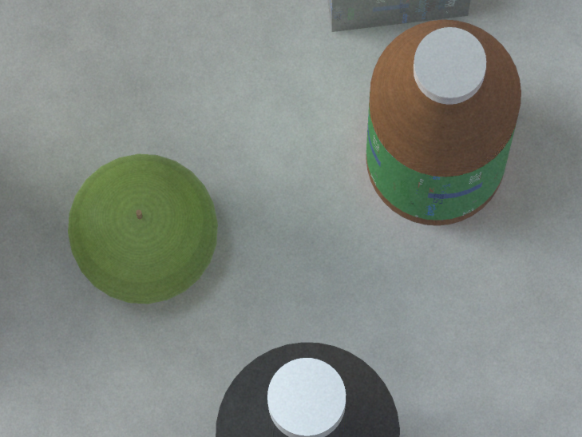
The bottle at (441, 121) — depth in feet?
roughly 5.3 ft
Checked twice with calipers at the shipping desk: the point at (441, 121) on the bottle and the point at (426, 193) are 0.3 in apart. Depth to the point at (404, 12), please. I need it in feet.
roughly 5.8 ft
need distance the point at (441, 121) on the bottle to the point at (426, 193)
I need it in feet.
That 0.3 in doesn't fit this picture. I'd estimate 0.3 ft.
